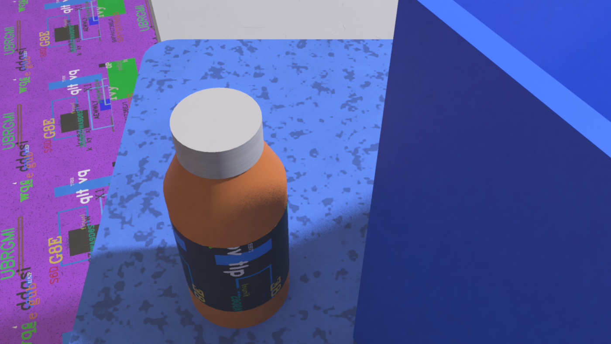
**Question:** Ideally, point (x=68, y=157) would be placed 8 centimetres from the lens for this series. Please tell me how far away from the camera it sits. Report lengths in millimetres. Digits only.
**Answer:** 1403

